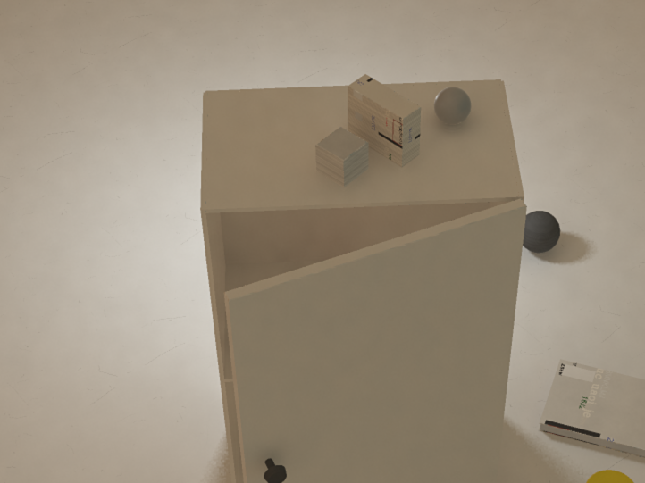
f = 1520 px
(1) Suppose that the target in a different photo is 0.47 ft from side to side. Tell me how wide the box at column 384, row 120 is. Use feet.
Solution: roughly 0.3 ft
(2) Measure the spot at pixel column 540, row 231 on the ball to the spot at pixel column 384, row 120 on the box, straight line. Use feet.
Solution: roughly 2.5 ft
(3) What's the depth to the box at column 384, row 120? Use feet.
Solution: roughly 5.5 ft
